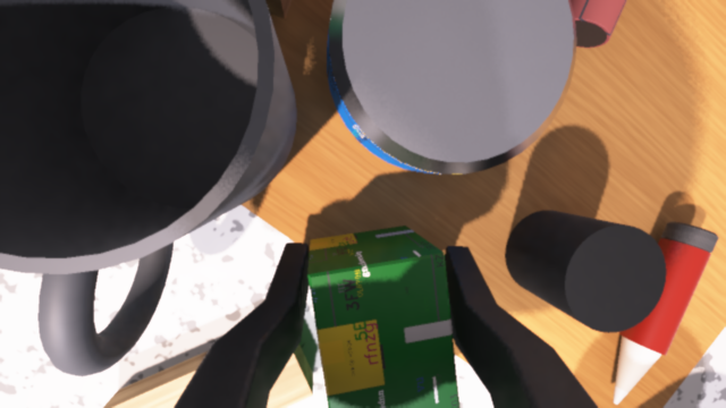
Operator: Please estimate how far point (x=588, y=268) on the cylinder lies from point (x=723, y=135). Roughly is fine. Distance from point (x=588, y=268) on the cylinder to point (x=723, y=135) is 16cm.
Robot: 16cm
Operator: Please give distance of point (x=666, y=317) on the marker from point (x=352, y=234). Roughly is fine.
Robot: 19cm
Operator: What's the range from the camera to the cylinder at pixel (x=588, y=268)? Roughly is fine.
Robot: 18cm
